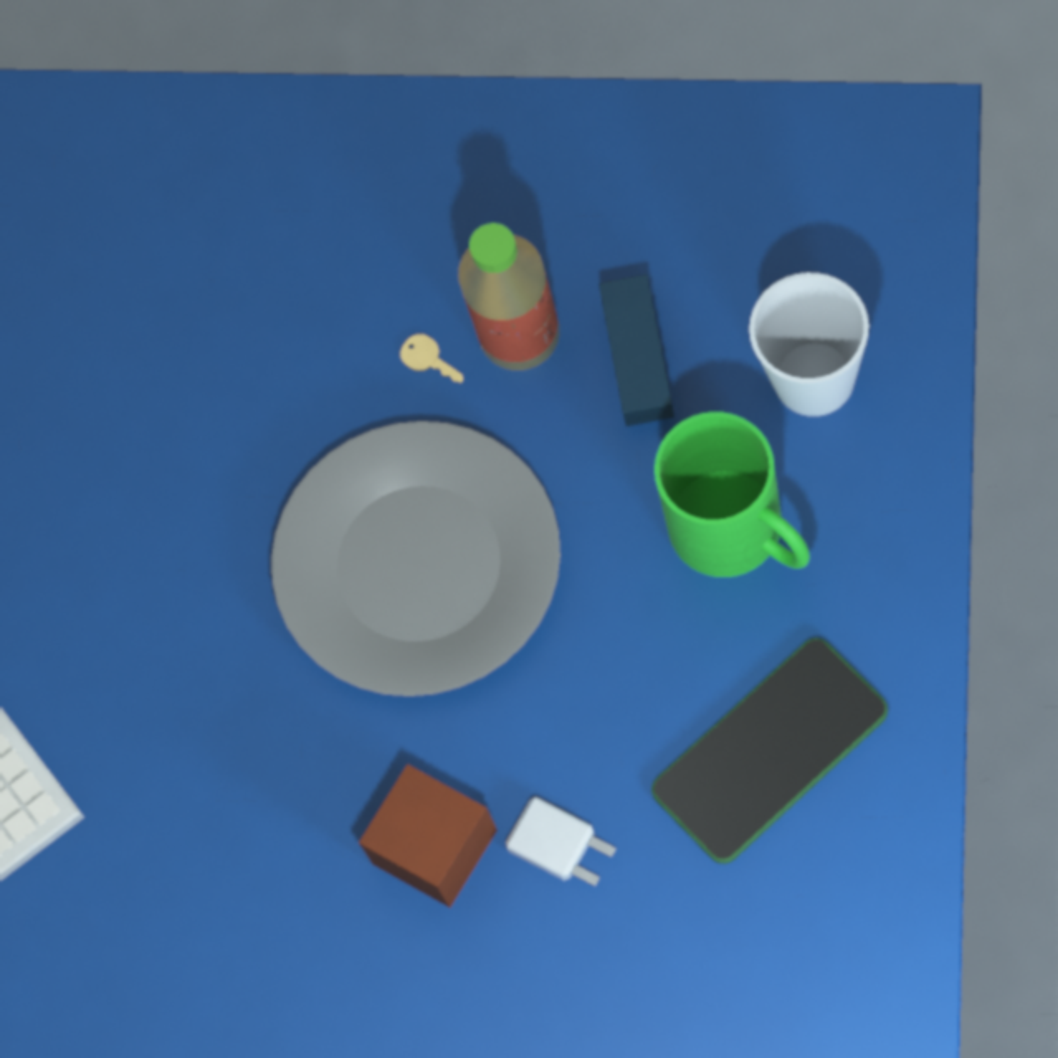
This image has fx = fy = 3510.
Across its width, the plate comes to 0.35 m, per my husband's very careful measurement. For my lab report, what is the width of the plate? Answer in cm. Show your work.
True size ≈ 35.0 cm, as given
So the width is 35.0 cm.
